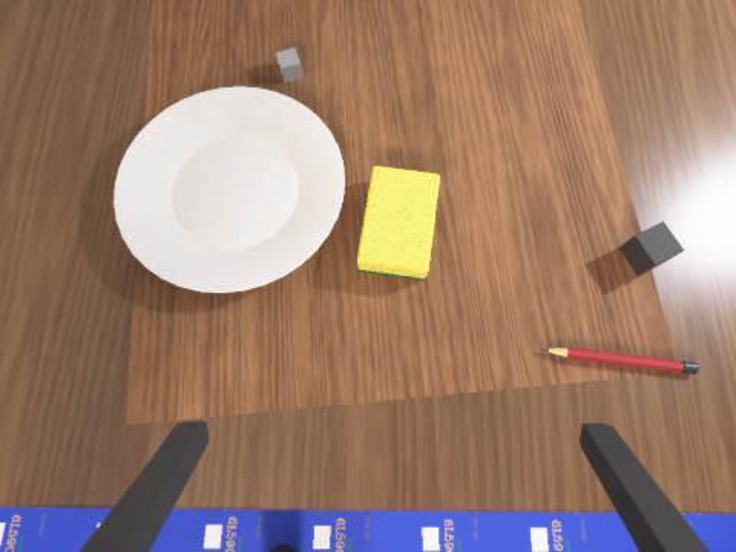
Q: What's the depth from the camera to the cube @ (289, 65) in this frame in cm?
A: Approximately 44.7 centimetres
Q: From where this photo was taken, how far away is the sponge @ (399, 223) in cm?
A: Approximately 39 centimetres
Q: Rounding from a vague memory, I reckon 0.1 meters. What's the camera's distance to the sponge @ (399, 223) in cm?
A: Approximately 39 centimetres
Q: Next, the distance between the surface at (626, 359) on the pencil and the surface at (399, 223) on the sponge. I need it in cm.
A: Approximately 20.7 centimetres
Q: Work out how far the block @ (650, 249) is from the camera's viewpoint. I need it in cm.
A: Approximately 37.7 centimetres
